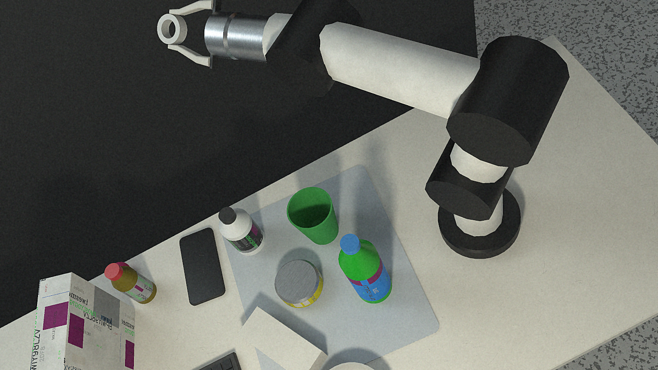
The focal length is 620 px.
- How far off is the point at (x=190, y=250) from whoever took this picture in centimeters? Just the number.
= 124.3
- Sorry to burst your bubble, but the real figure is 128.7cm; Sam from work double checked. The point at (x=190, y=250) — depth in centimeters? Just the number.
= 128.7
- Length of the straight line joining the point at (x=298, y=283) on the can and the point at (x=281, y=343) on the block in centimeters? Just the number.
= 11.5
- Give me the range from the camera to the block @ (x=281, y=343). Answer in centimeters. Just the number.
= 110.3
